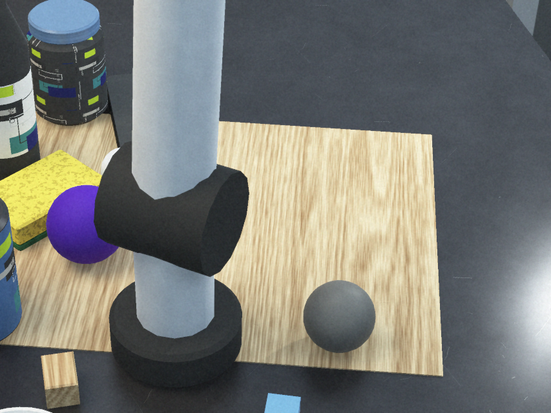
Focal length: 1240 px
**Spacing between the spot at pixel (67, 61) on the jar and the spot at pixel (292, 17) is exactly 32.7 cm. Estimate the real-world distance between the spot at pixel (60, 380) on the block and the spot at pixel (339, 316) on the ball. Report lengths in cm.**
21.4 cm.

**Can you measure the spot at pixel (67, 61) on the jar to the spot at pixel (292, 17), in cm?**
32.7 cm.

